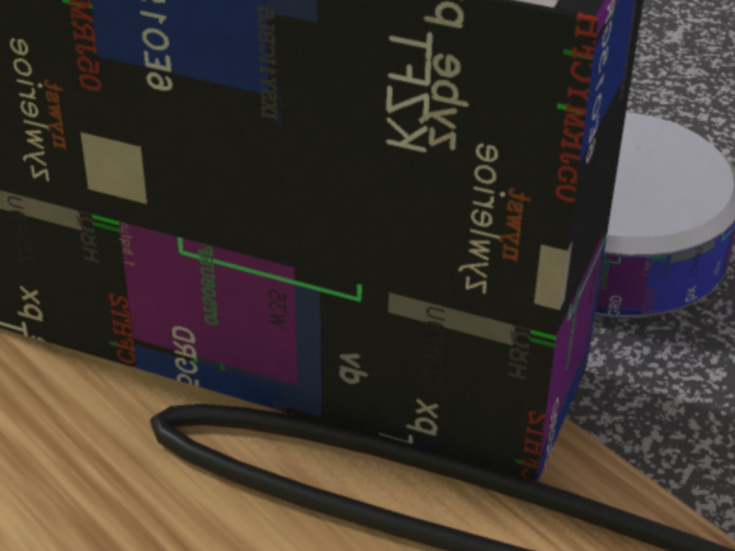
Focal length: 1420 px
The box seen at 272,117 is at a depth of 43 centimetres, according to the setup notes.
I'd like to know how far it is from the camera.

43 centimetres

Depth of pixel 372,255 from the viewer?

approx. 44.7 centimetres

